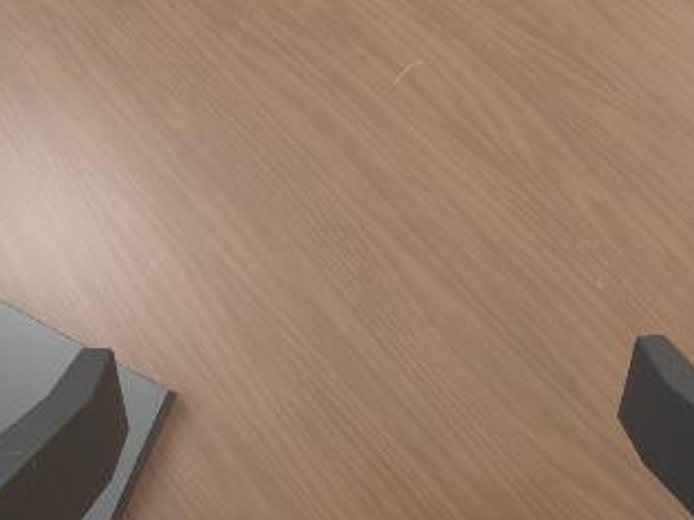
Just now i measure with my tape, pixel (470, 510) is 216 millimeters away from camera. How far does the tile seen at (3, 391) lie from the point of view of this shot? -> 249 millimeters
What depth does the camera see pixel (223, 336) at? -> 250 millimeters
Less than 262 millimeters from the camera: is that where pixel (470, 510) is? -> yes
